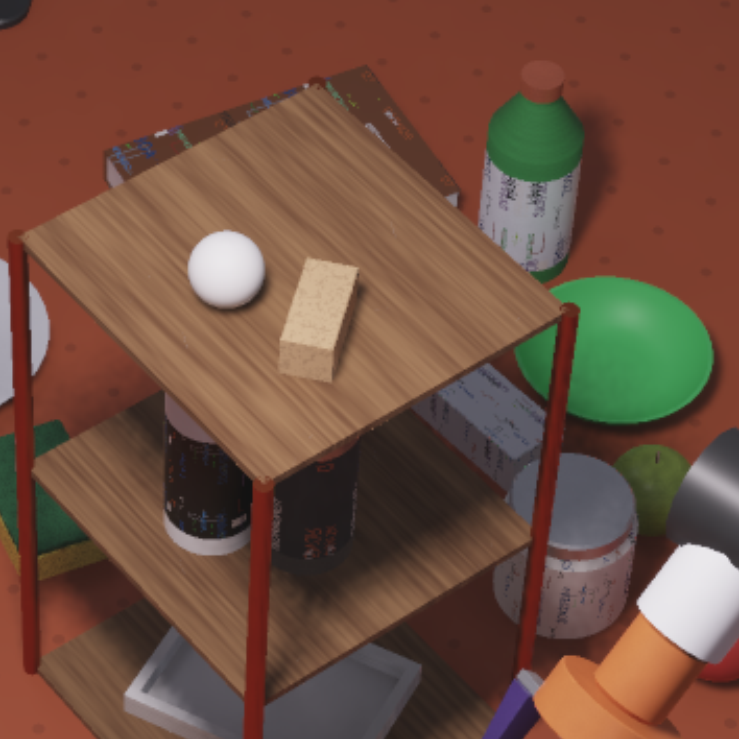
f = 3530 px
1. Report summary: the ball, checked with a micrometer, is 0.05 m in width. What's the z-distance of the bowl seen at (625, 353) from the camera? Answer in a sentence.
In camera coordinates, the bowl seen at (625, 353) has a depth of 3.01 m.
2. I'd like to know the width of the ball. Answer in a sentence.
Width-wise, the ball comes in at 0.05 m.
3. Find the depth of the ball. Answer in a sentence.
Measured from the camera, the ball is 2.34 m away.
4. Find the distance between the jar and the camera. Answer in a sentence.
The z-distance from the camera to the jar is 2.73 m.
